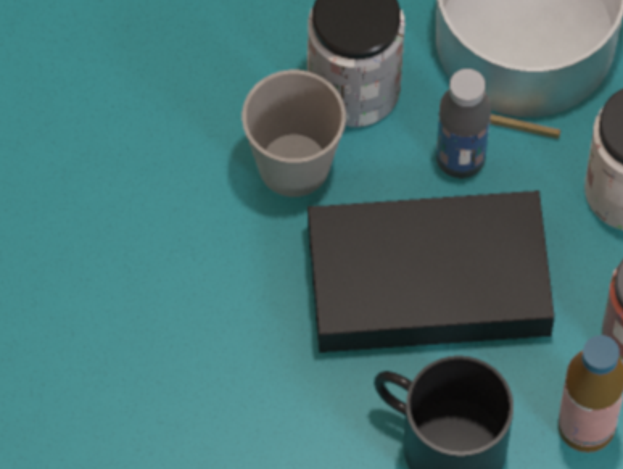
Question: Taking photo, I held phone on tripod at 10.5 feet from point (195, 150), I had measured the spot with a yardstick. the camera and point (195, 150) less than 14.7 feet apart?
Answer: Yes.

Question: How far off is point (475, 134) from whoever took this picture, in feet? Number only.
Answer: 10.2

